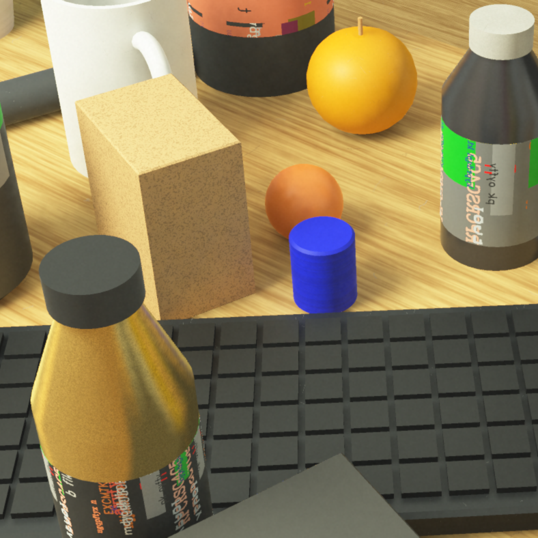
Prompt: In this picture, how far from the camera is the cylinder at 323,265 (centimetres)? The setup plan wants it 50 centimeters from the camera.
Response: 63.4

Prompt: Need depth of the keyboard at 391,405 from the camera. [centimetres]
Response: 58.4

